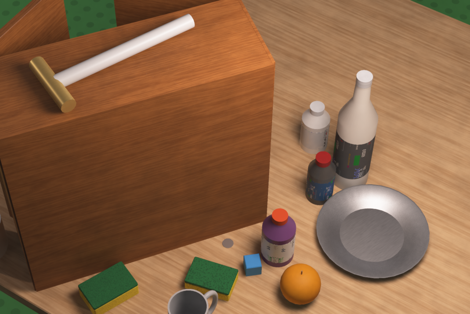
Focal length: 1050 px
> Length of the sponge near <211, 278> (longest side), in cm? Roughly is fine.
9 cm
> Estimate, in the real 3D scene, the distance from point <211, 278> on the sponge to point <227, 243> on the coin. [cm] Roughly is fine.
10 cm
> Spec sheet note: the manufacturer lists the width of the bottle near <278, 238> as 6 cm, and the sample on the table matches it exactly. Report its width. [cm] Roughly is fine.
6 cm
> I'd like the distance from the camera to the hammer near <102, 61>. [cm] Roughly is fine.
161 cm
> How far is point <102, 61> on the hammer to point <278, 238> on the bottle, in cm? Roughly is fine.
47 cm
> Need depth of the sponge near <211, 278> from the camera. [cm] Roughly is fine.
186 cm
